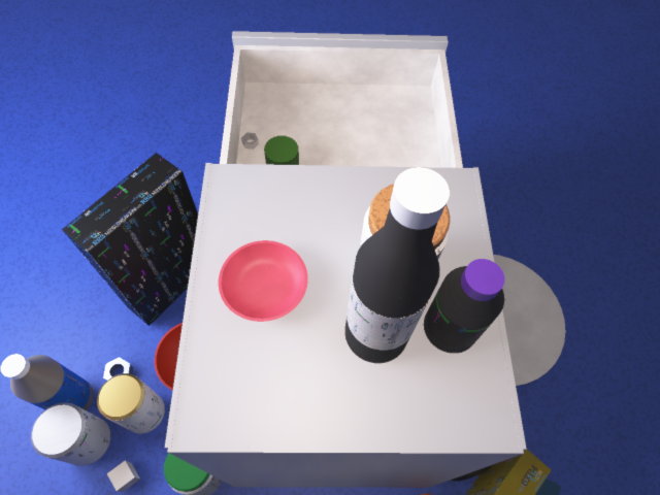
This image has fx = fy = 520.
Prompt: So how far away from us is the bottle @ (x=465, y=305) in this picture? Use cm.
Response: approximately 40.2 cm

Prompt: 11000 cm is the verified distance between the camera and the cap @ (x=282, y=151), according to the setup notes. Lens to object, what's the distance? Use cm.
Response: I think there's been a mix-up: it looks like 64.6 cm, not 11000 cm.

